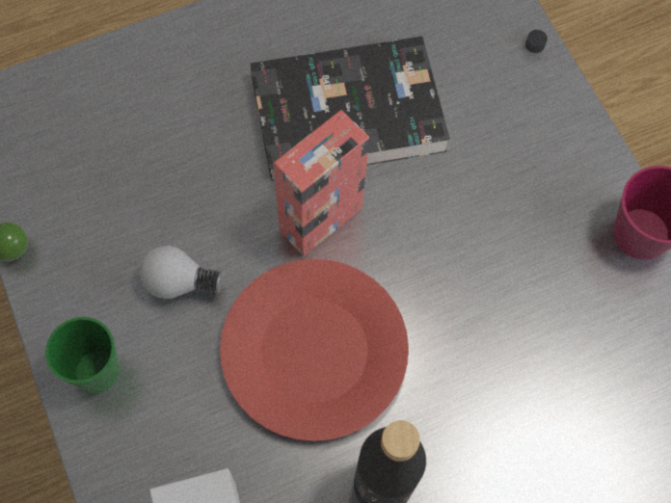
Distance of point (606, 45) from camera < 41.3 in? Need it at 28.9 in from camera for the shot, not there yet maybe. Nope.
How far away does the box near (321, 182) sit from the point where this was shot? Roughly 37.9 in.
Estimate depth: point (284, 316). Roughly 41.9 in.
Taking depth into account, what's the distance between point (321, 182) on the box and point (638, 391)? Roughly 15.9 in.
